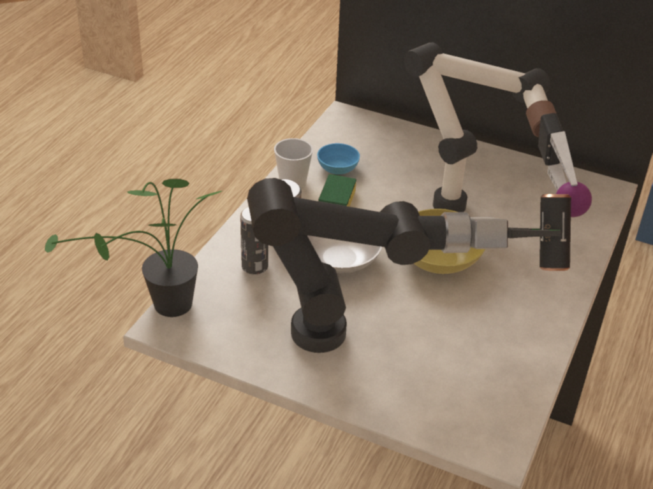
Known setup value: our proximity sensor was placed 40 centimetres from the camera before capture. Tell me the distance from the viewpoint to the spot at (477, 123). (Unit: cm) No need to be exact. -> The scene depth at the spot at (477, 123) is 235 centimetres.
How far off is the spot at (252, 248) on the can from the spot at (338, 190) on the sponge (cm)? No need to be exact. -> The distance from the spot at (338, 190) on the sponge to the spot at (252, 248) on the can is 30 centimetres.
